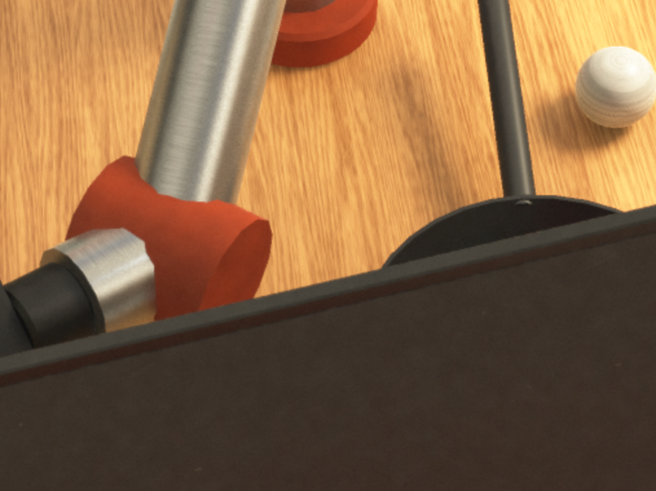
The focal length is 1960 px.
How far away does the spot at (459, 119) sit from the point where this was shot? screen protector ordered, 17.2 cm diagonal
137.8 cm

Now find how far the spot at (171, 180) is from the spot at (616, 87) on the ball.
34.6 cm

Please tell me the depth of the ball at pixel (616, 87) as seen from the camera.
133.2 cm

